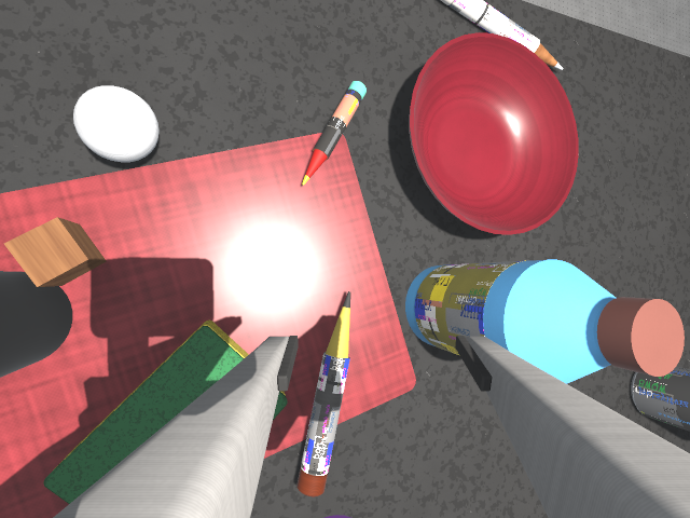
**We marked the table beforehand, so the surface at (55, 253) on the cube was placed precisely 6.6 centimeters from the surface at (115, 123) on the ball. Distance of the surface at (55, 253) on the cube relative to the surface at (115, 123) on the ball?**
6.6 centimeters

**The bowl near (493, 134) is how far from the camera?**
26.1 centimeters

